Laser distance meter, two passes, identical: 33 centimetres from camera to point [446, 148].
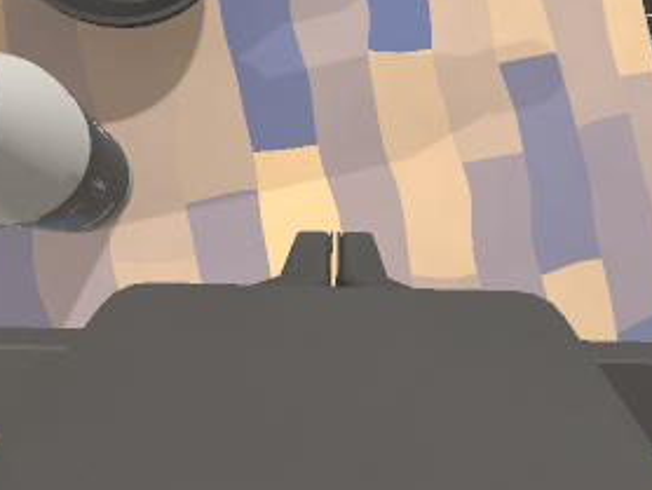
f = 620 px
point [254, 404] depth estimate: 6.3 centimetres.
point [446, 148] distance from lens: 33 centimetres.
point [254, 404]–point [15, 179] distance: 14.2 centimetres.
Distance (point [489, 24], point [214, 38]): 14.9 centimetres.
